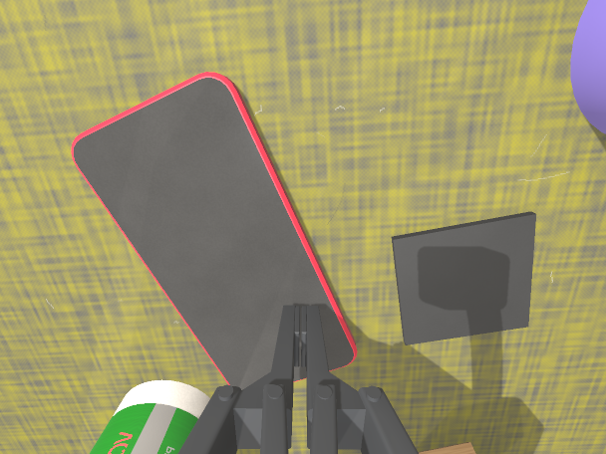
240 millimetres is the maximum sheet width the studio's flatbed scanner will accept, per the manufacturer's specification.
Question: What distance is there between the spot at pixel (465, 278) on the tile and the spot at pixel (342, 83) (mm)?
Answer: Roughly 106 millimetres in a straight line.

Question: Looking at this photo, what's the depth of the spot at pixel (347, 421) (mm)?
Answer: 97 millimetres from the camera.

